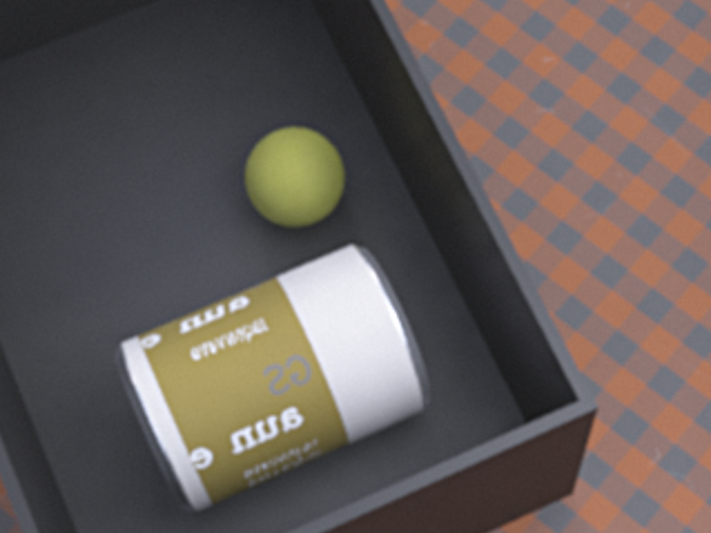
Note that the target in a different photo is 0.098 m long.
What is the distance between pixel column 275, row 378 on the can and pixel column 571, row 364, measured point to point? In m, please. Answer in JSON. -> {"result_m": 0.12}
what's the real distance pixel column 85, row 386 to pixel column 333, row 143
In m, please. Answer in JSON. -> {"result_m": 0.156}
